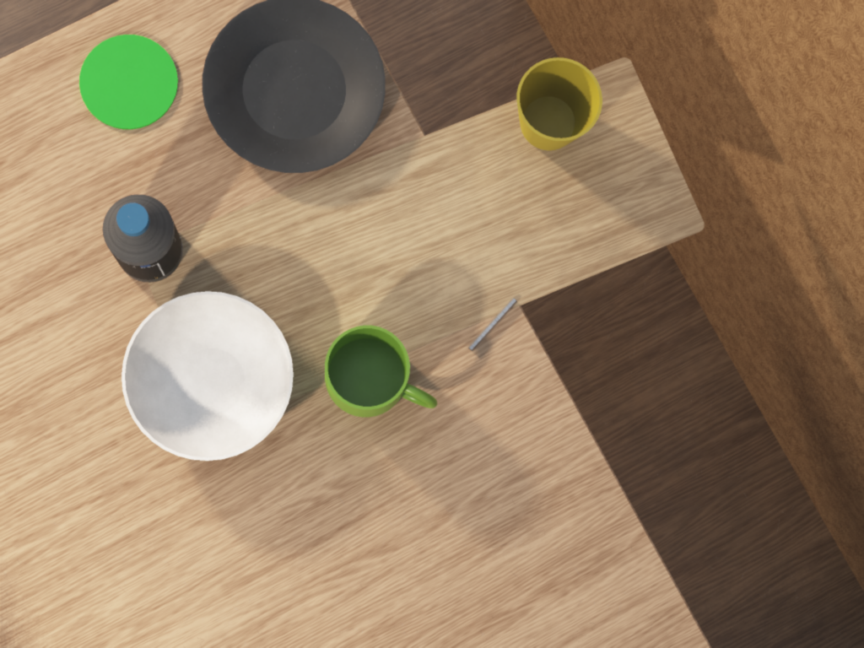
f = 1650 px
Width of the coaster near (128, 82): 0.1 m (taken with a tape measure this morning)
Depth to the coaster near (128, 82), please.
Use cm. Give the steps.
True span = 10.0 cm, as given
Endpoints: (79, 82), (177, 82)
Span in the image = 177 - 79 = 98 px
Depth = focal length * true span / span in the image = 1650 * 10.0 / 98 = 168.4 cm
